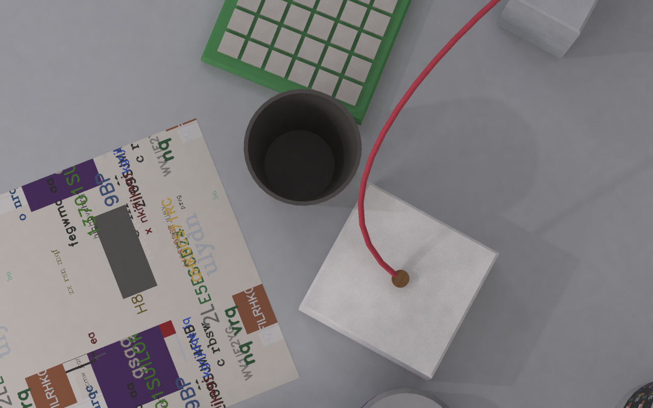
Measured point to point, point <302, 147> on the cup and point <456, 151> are 0.12 meters apart.
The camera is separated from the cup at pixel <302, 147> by 1.58 meters.
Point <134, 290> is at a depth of 1.57 meters.
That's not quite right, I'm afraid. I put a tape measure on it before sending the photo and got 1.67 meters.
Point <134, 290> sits 1.67 meters from the camera.
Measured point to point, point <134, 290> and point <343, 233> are 0.18 meters apart.
